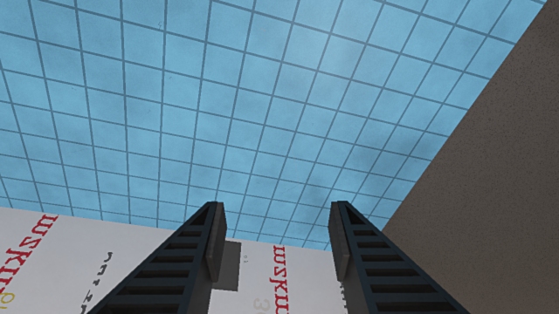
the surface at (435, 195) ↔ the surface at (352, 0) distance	156.3 centimeters
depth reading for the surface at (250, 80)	25.9 centimeters
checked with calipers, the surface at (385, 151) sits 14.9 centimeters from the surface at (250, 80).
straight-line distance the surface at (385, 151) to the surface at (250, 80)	14.9 centimeters
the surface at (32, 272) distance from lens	26.9 centimeters
